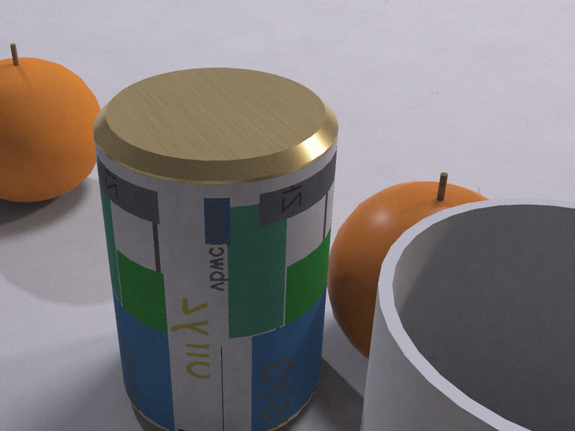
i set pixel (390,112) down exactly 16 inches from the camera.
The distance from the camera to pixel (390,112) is 16 inches.
